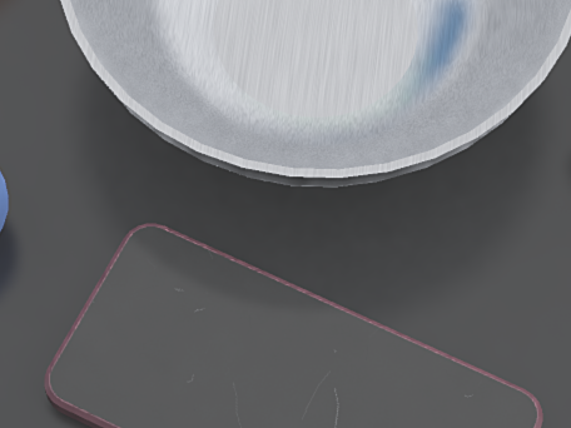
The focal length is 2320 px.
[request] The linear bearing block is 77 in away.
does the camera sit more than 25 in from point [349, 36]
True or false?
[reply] True
